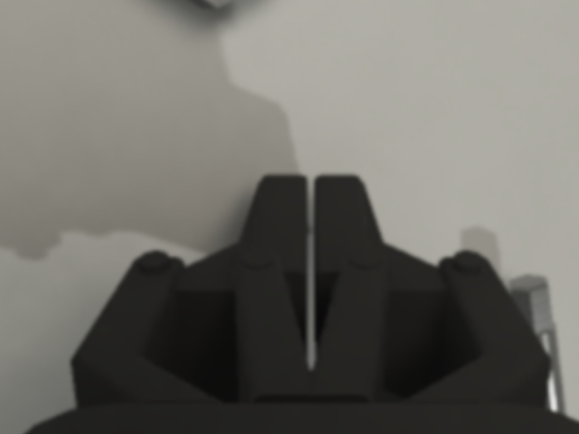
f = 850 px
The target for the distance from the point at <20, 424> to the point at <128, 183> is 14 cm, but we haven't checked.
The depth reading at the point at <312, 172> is 17 cm.
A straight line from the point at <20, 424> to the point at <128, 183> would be 5 cm long.
